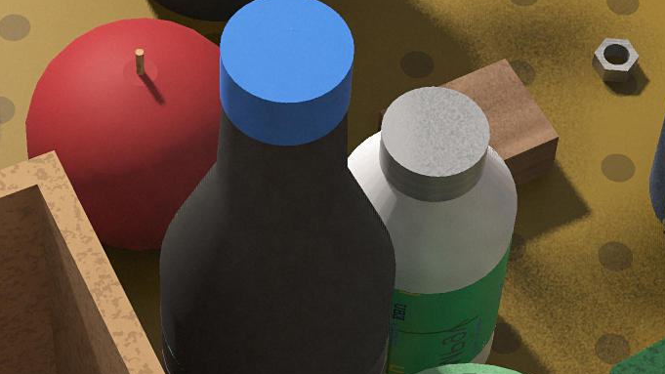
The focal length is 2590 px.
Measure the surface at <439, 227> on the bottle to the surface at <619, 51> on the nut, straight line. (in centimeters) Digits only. 16.6
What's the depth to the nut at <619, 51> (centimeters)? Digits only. 86.5
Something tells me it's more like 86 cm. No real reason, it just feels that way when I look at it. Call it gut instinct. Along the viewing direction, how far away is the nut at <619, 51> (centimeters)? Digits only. 86.5
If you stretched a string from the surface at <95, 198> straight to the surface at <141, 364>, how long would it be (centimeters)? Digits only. 17.9
